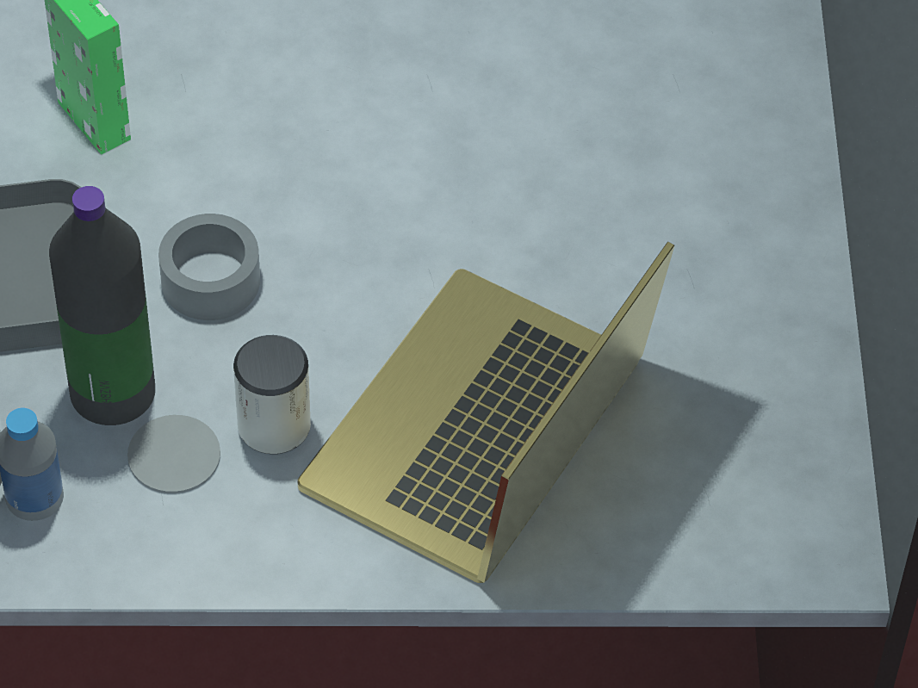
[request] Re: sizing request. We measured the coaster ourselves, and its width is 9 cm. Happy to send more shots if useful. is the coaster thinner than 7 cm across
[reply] No
